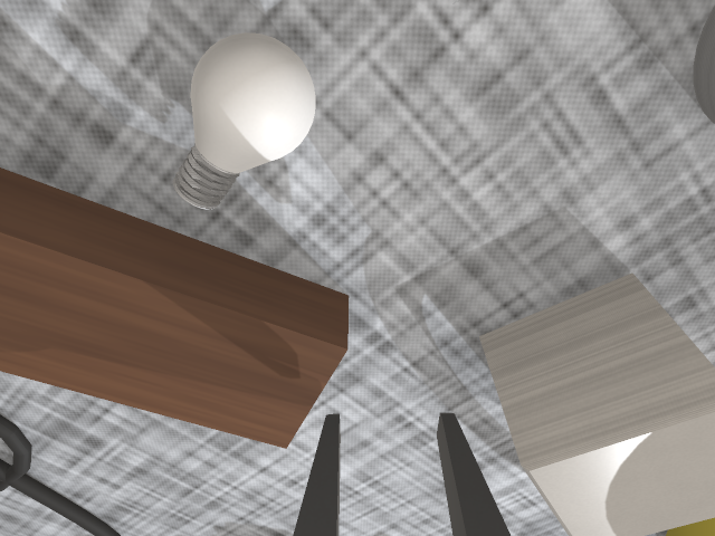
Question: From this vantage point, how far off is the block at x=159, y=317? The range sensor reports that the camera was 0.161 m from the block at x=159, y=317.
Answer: 0.161 m

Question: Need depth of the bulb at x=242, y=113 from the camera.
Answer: 0.12 m

